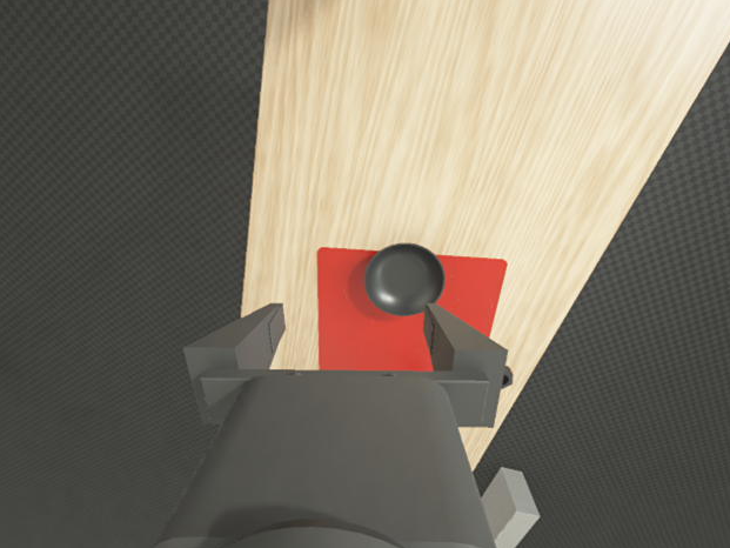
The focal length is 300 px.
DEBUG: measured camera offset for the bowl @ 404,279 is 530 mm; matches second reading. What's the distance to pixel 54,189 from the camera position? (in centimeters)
Roughly 142.8 centimeters.
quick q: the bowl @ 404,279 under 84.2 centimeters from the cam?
Yes.
